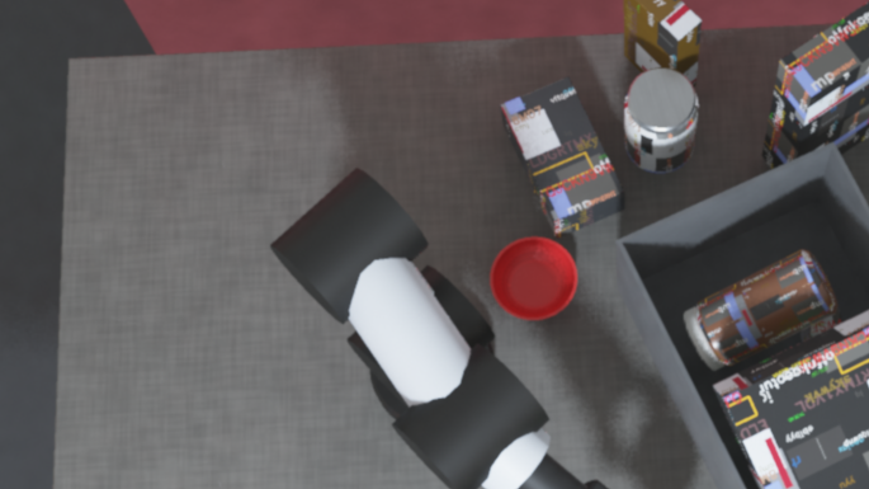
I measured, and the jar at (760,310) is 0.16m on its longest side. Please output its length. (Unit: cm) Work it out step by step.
Actual size = 16.0 cm, as given
No estimate is needed, so the answer is 16.0 cm.
